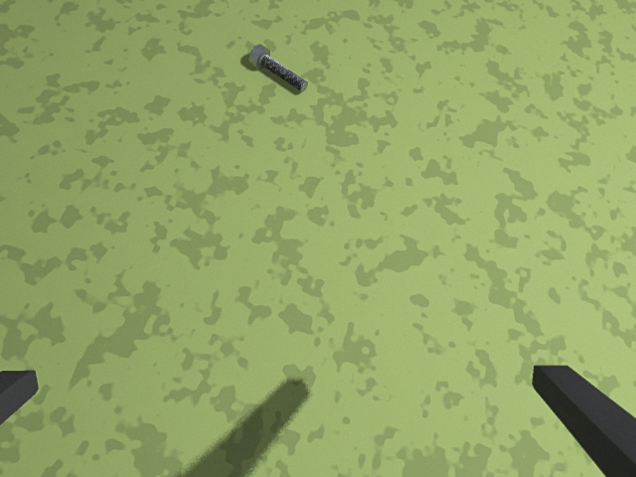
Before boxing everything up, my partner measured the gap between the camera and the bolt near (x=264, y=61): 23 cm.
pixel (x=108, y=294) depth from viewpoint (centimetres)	18
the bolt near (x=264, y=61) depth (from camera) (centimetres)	23
